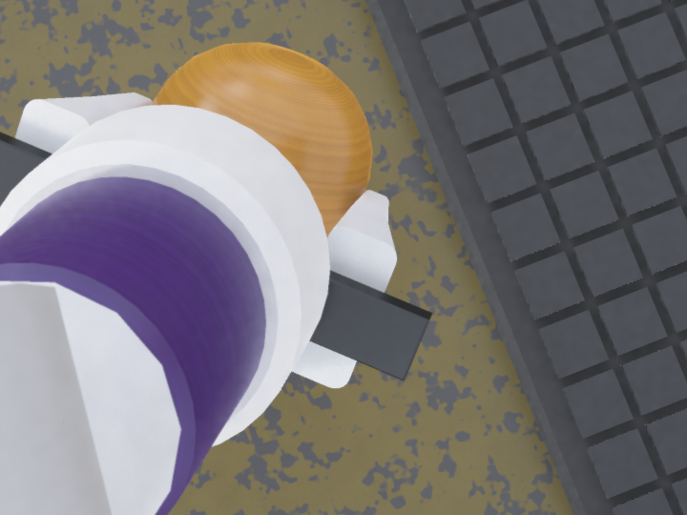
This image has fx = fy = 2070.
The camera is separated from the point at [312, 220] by 18 inches.
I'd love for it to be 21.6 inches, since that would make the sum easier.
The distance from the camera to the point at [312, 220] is 18 inches.
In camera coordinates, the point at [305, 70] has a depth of 20.8 inches.
